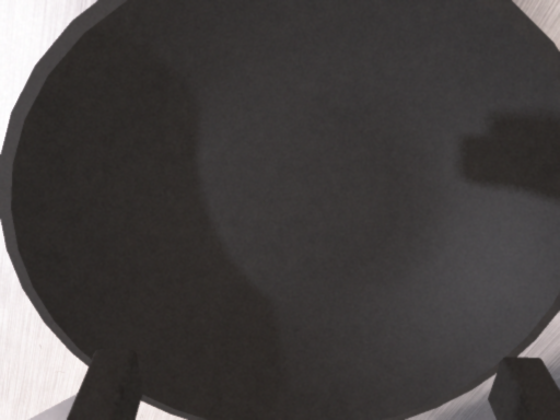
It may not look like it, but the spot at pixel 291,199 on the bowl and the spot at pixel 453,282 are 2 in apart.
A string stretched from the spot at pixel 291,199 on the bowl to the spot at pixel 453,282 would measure 2 in.
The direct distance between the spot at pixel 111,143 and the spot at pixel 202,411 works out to 3 in.
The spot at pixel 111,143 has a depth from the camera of 5 in.
